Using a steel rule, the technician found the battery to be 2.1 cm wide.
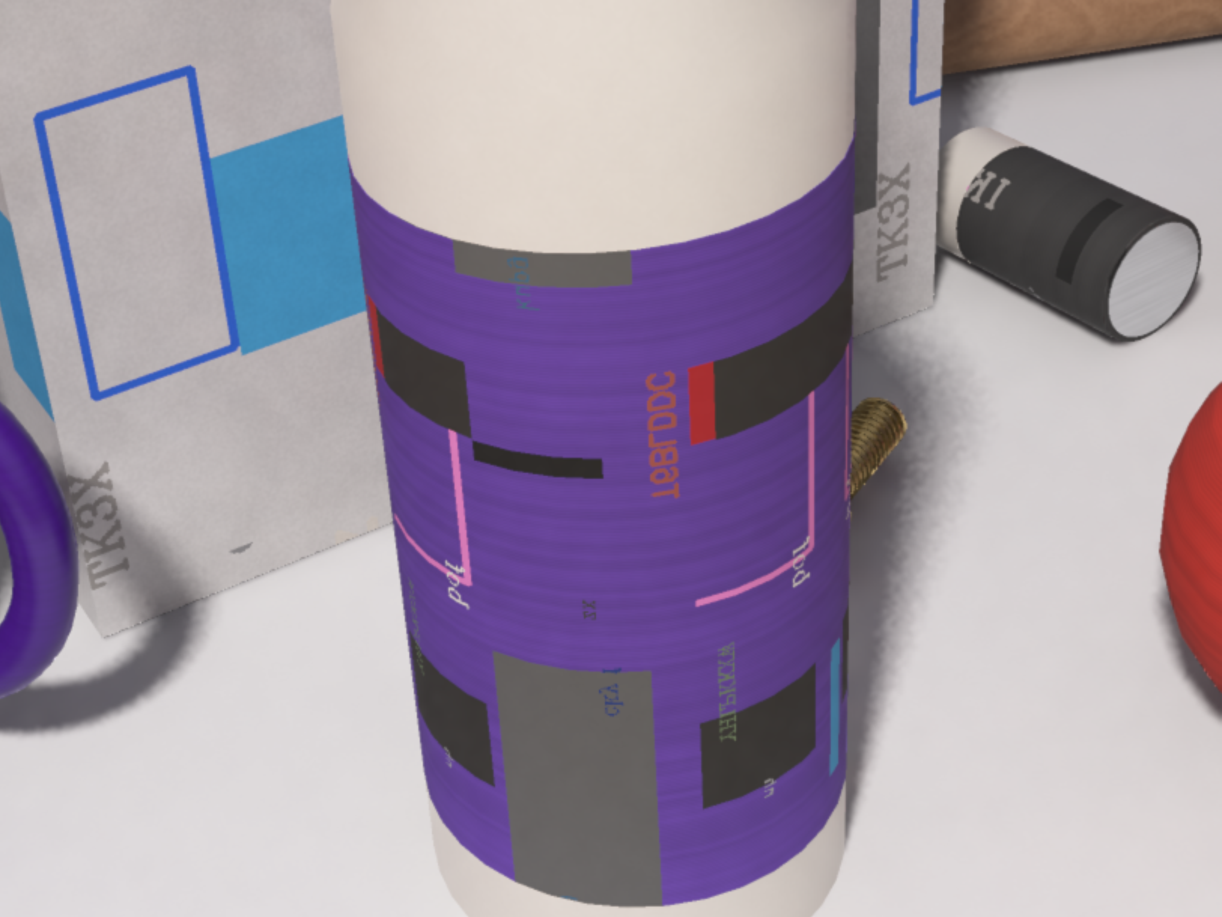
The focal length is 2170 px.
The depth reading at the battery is 34.4 cm.
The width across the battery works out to 2.1 cm.
